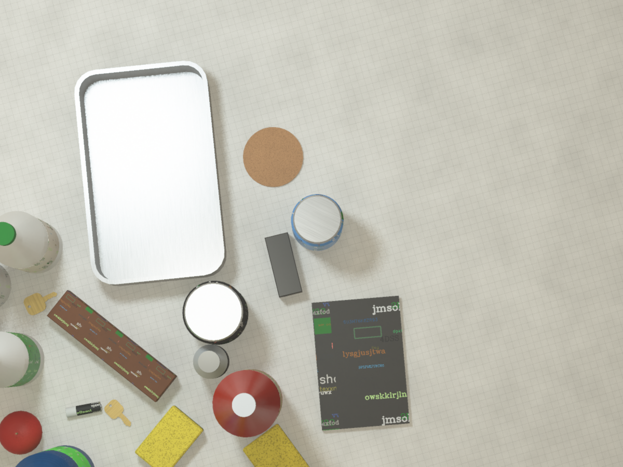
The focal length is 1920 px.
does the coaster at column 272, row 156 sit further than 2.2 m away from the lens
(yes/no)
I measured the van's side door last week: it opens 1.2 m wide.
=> yes
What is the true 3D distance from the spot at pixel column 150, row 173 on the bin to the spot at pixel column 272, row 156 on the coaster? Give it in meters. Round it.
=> 0.2 m
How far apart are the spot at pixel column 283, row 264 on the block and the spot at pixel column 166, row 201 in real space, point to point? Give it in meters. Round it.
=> 0.2 m
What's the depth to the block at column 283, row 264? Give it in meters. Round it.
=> 2.7 m
